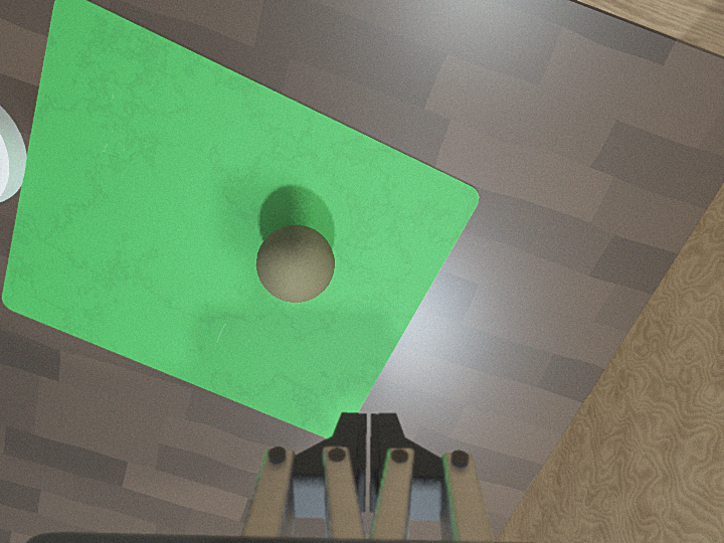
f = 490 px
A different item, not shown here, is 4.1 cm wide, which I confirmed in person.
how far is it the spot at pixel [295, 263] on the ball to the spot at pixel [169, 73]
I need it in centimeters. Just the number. 15.9
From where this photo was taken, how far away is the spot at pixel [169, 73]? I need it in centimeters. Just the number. 34.2
